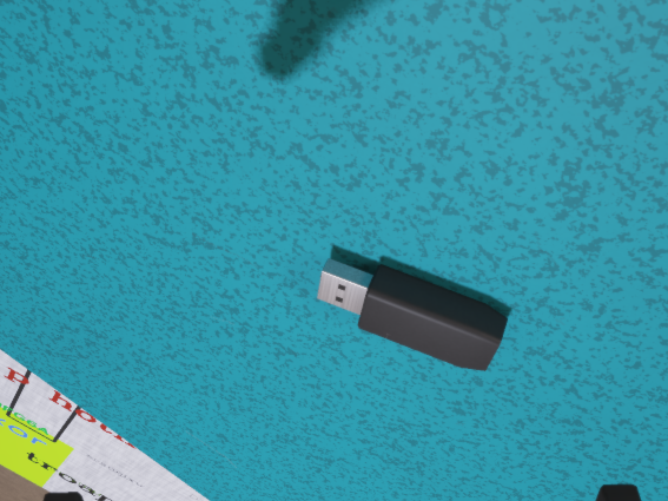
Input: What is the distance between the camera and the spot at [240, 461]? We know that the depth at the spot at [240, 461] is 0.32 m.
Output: 0.32 m
